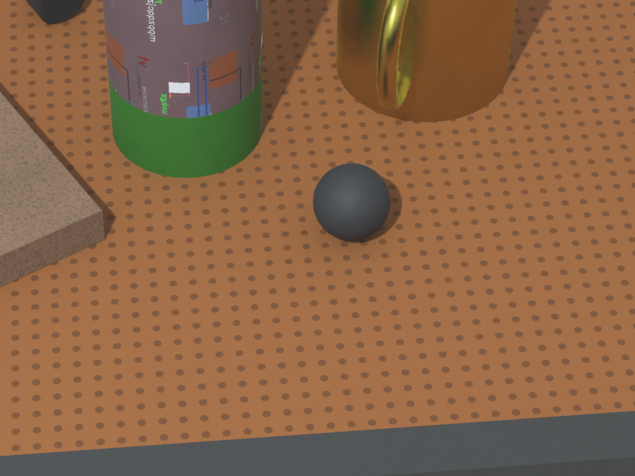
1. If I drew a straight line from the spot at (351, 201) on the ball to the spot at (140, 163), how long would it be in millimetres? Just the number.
120
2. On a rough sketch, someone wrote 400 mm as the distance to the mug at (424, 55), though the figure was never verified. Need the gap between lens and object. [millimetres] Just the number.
1056
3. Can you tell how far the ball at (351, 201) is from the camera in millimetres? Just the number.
1002
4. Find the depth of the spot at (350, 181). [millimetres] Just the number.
1005
